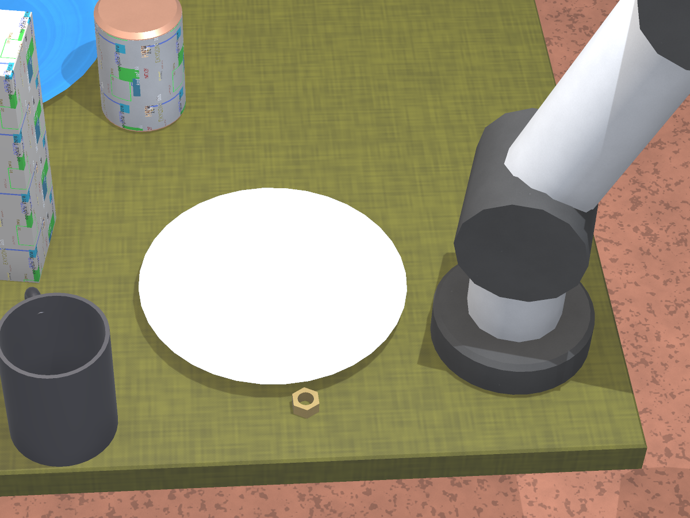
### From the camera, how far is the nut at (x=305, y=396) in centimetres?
130.2 centimeters

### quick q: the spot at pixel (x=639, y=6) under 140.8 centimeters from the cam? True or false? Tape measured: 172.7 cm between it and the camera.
False

